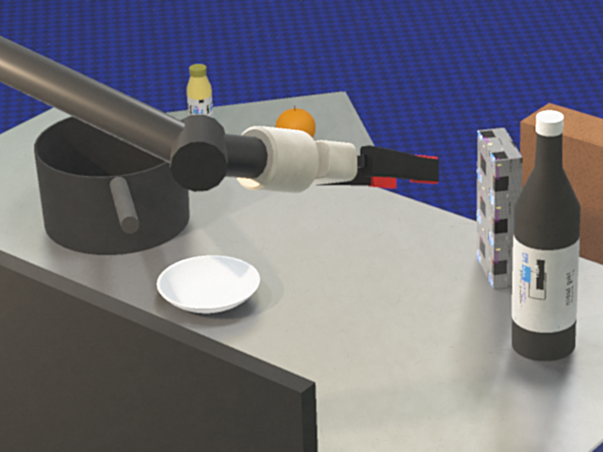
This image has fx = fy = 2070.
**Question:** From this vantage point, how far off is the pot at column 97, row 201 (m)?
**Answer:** Roughly 2.63 m

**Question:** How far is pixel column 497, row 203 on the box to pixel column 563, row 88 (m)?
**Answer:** Roughly 2.45 m

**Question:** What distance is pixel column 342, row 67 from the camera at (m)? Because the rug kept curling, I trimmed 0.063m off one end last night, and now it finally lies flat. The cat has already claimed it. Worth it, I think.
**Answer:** Roughly 5.06 m

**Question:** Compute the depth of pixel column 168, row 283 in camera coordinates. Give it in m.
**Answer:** Roughly 2.58 m

